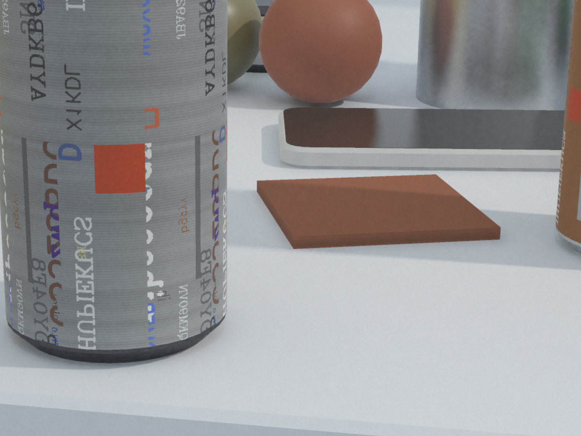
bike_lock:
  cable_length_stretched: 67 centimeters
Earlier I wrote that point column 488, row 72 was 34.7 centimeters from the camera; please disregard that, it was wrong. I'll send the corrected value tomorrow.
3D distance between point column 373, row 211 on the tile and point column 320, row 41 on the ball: 16.8 centimeters
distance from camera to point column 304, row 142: 45.6 centimeters
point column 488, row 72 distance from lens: 54.5 centimeters
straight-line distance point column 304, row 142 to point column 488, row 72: 12.8 centimeters
